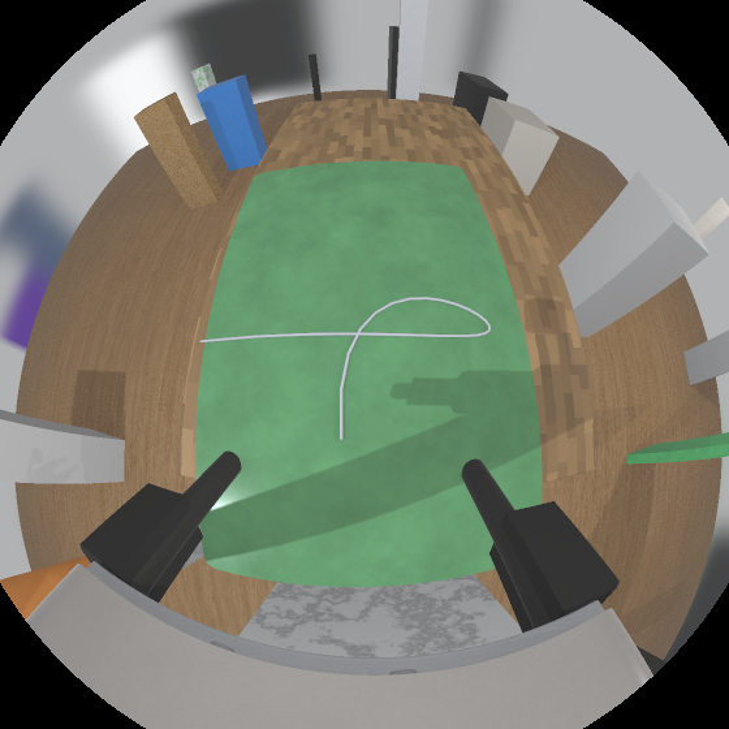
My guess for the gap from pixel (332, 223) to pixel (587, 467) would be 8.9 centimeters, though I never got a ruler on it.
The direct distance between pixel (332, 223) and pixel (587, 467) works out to 46.3 centimeters.
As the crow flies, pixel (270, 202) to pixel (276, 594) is 81.2 centimeters.
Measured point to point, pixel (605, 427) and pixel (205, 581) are 245.9 centimeters apart.
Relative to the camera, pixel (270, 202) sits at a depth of 34.3 centimeters.
